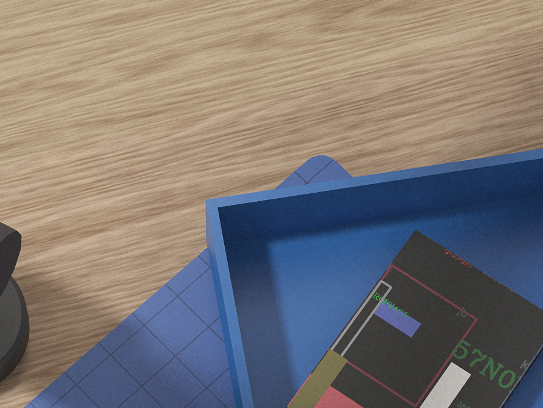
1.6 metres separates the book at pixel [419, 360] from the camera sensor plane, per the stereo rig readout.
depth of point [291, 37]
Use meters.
2.55 metres.
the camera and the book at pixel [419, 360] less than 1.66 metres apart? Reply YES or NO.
YES.
